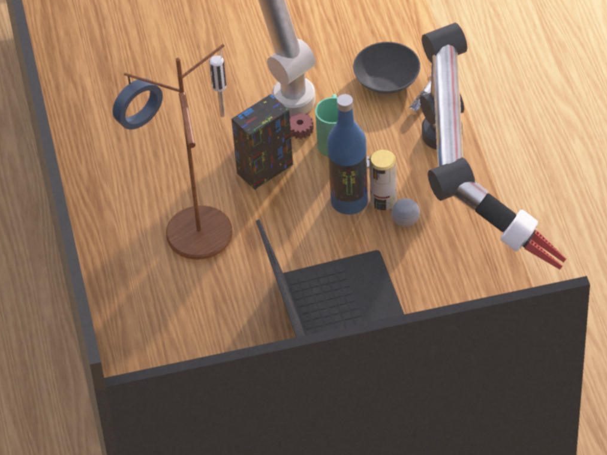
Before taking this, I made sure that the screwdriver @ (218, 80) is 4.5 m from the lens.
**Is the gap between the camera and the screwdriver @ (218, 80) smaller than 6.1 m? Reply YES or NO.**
YES.

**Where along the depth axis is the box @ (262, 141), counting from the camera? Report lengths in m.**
Roughly 4.8 m.

